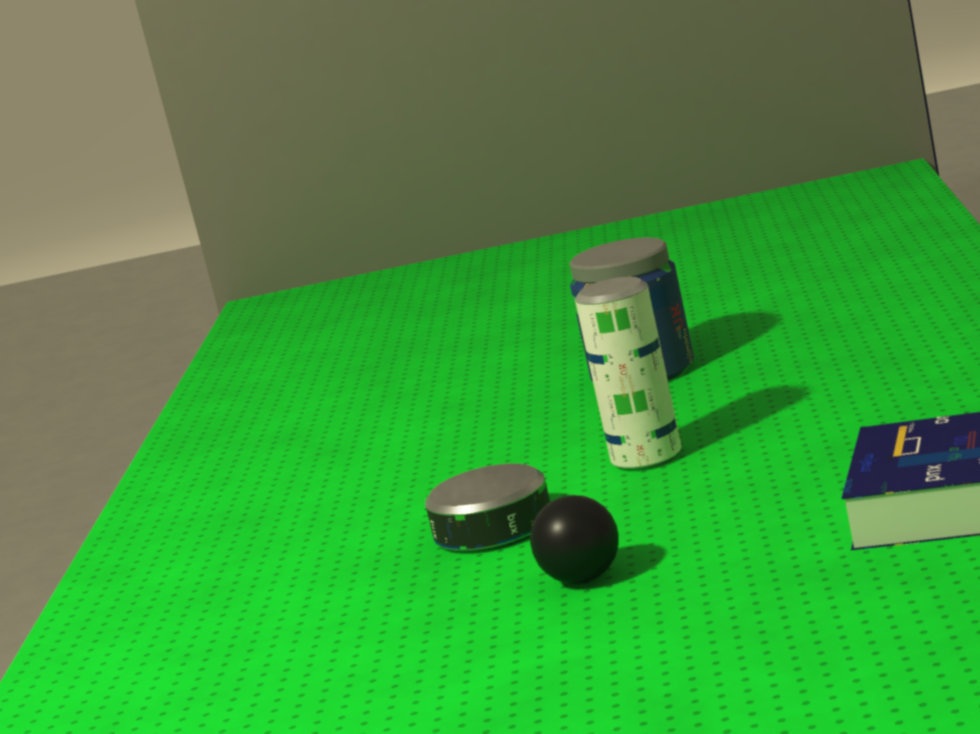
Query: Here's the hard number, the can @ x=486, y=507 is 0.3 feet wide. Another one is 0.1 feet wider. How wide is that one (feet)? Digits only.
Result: 0.4
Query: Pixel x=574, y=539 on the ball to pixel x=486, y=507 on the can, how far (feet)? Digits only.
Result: 0.5
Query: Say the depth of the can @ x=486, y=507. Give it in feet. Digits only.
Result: 5.3
